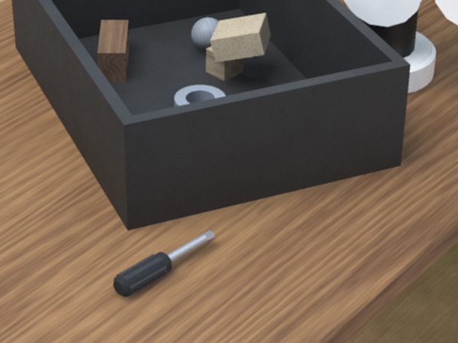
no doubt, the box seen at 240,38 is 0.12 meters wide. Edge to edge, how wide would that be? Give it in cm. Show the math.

Real size = 12.0 cm (your figure)
Answer: 12.0 cm
